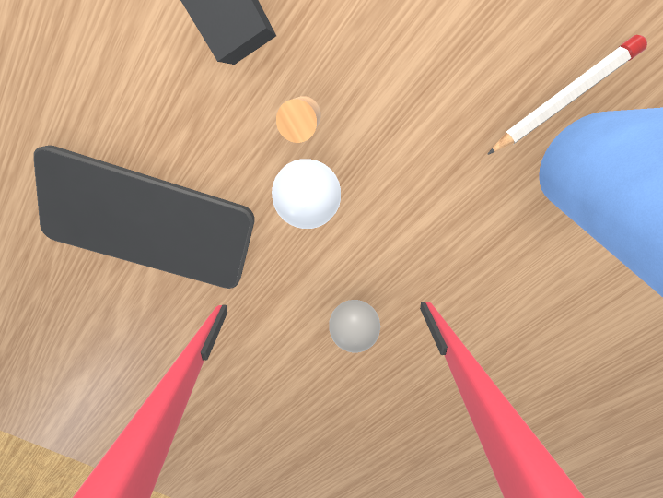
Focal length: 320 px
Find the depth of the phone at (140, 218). Maybe 8.8 inches.
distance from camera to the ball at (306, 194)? 7 inches, roughly.
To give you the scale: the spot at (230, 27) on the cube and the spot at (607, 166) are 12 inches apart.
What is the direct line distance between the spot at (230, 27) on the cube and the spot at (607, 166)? 12 inches
